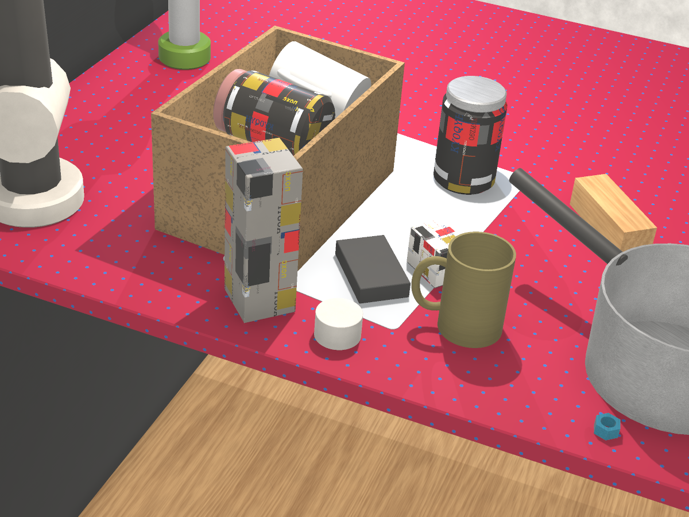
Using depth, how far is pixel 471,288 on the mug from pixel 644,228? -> 0.32 metres
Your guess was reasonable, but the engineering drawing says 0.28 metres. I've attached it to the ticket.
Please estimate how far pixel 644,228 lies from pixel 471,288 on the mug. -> 0.28 metres
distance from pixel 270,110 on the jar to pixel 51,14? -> 0.41 metres
